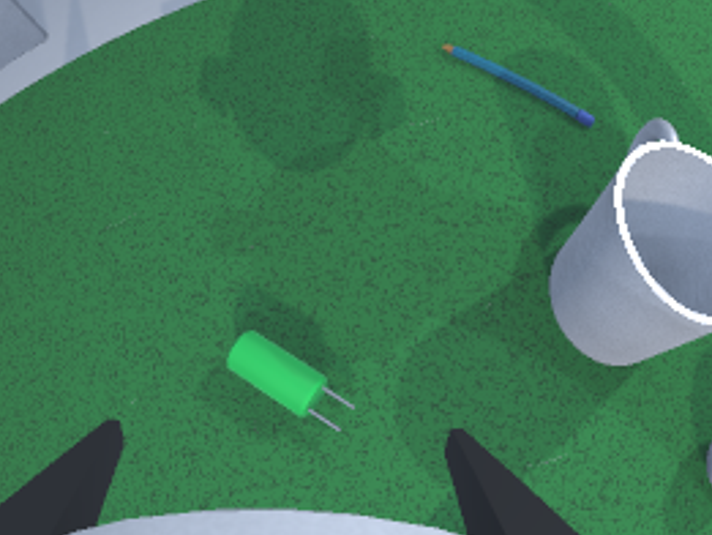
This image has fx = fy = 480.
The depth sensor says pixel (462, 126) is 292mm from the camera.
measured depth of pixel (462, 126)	292mm
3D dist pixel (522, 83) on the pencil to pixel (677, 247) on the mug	141mm
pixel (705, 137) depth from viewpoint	280mm
